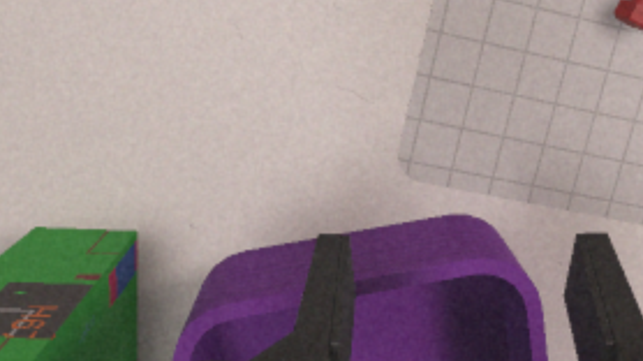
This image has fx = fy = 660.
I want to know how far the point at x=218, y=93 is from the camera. 9.1 inches
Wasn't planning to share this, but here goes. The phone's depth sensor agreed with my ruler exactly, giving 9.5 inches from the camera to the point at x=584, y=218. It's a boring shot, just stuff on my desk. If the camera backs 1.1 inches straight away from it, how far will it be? 10.6 inches
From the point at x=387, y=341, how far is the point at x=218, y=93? 4.4 inches
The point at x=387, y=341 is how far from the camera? 10 inches
